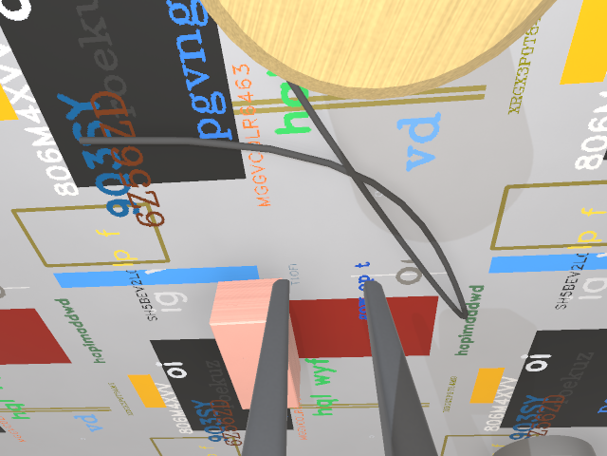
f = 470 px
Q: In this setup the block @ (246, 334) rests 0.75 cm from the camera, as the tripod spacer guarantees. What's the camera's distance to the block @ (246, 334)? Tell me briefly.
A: About 27.4 cm, going by the photo. Is 0.75 cm a typo?
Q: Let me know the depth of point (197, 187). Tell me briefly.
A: Somewhere near 24.9 cm.
